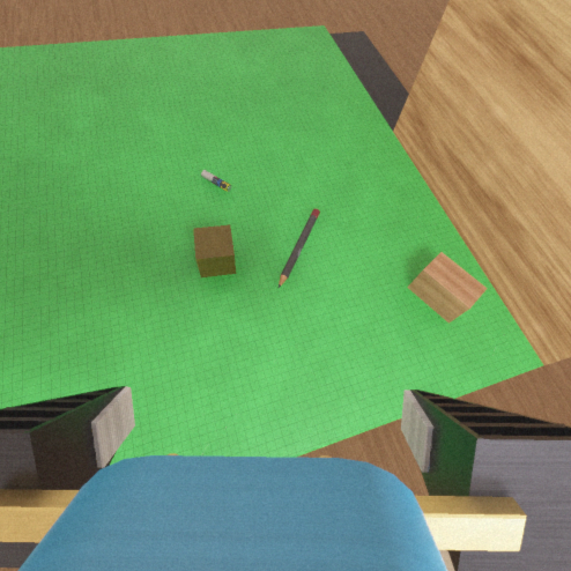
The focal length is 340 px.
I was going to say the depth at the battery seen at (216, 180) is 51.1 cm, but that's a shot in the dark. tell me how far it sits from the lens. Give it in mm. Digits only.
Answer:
448
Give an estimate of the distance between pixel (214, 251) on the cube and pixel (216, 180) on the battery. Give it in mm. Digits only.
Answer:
135
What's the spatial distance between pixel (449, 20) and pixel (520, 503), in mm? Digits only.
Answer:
948
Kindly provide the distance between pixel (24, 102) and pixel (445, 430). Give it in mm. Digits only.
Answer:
664
